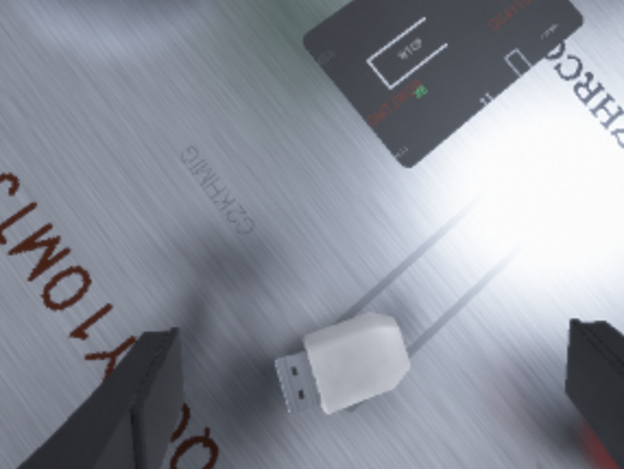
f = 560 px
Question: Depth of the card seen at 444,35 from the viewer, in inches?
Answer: approximately 6.9 inches

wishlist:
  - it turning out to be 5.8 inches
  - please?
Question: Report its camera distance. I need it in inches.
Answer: approximately 6.9 inches

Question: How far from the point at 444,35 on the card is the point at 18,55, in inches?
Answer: approximately 5.2 inches

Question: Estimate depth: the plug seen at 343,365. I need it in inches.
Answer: approximately 6.2 inches

